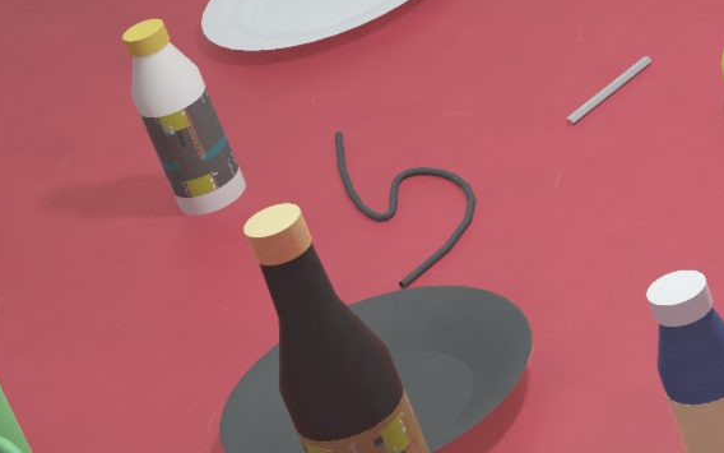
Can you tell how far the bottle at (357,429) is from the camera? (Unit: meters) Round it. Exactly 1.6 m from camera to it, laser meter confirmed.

1.6 m

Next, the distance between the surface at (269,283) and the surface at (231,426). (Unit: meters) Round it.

0.3 m

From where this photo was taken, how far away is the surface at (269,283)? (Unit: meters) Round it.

1.6 m

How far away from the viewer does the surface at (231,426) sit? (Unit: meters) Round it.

1.9 m

